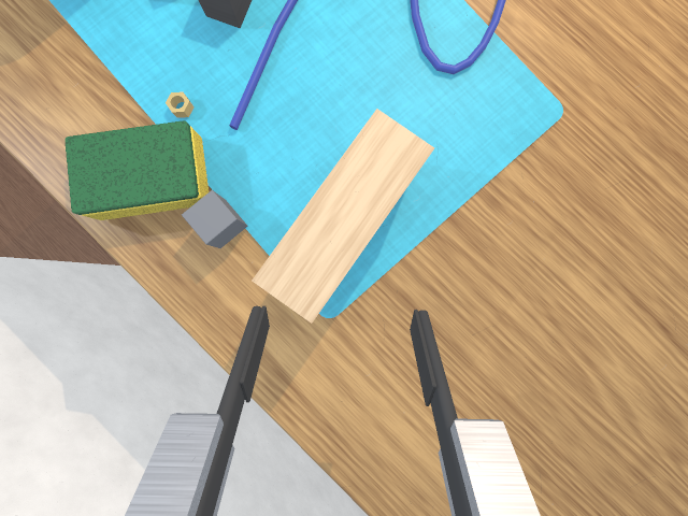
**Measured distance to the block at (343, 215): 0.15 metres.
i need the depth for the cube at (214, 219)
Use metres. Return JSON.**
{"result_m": 0.18}

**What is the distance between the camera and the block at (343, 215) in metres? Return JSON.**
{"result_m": 0.15}

